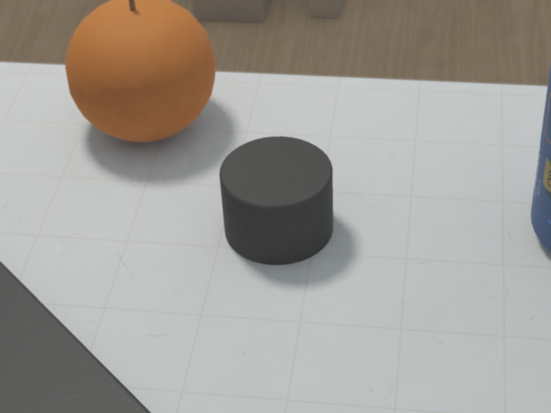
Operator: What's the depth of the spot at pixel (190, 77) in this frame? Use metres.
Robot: 0.512
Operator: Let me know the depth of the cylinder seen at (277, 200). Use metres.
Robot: 0.461
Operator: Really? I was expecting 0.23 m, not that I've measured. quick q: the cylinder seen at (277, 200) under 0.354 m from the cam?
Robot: nope
